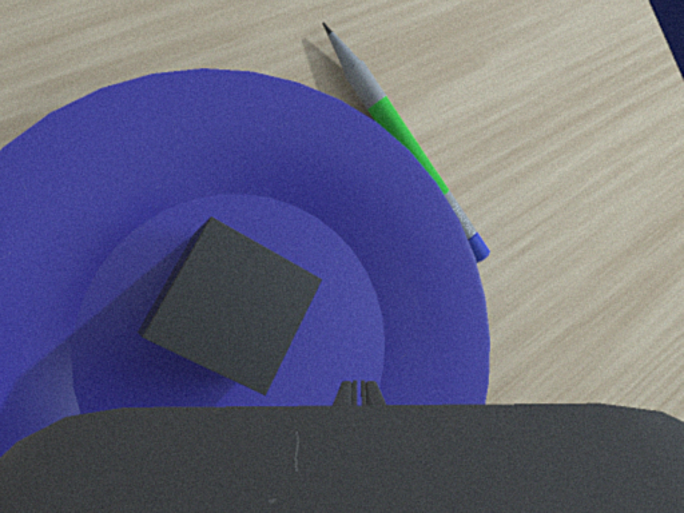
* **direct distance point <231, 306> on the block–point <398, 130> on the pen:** 11.9 cm
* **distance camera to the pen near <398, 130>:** 24.5 cm
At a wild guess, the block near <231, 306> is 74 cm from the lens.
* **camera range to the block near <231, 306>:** 17.3 cm
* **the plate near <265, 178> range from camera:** 22.3 cm
